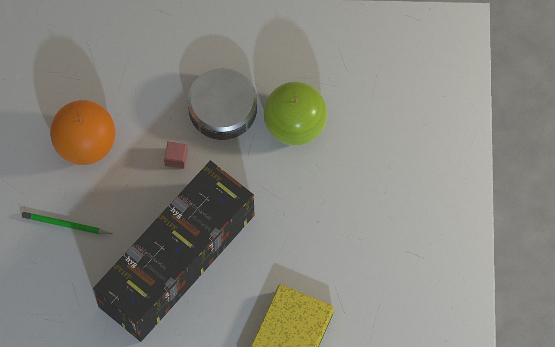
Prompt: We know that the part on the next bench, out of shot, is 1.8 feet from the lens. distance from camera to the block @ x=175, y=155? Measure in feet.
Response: 7.7 feet

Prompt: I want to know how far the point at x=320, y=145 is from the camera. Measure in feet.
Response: 7.8 feet

